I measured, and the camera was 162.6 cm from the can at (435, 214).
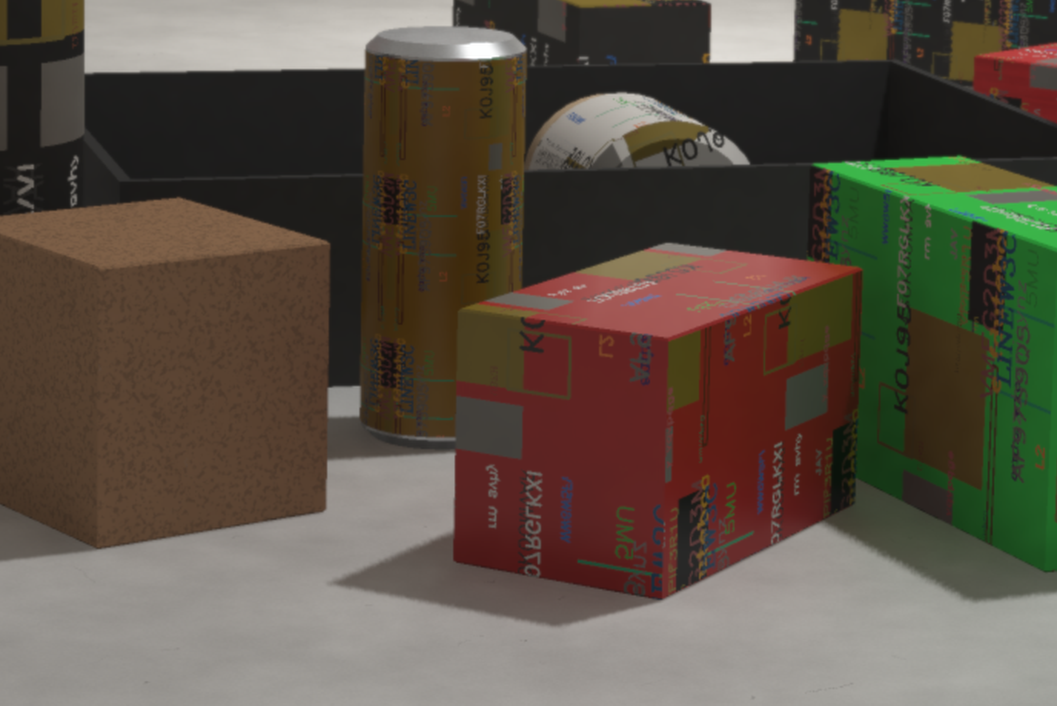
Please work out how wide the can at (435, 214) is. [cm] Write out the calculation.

Distance from the camera = 162.6 cm (your figure)
Edges: (363, 236), (522, 238)
Size in the image = √((522 - 363)² + (238 - 236)²) = 159 px
Focal length ≈ 3660 px
Physical size = distance from the camera · size in the image / focal length = 162.6 · 159 / 3660 = 7.1 cm
